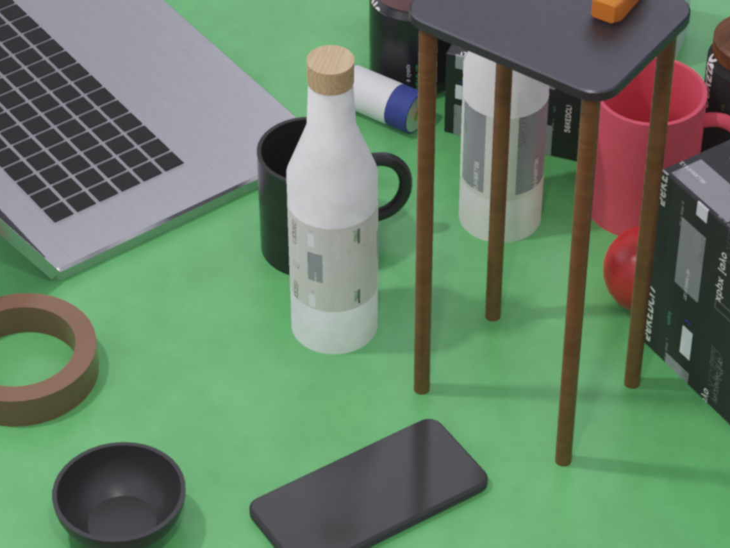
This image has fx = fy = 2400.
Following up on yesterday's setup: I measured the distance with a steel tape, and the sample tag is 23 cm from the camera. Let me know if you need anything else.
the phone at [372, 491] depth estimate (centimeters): 154
